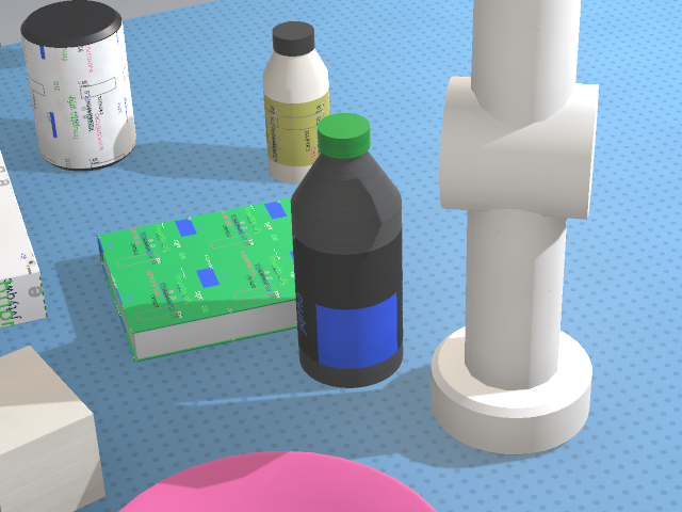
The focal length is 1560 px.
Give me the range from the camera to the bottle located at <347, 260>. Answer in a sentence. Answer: It's 35.5 inches away.
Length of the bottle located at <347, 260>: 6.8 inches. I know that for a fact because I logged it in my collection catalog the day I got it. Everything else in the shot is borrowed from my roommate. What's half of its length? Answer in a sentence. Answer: It works out to 3.4 inches.
